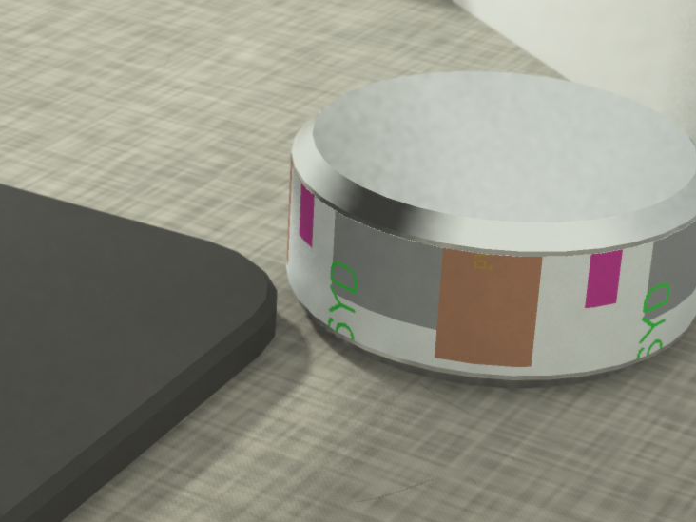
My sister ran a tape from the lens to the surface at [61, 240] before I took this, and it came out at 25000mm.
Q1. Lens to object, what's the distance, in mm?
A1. 25000mm can't be right. It looks like about 416mm.

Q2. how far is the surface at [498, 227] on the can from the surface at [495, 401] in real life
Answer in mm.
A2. 34mm

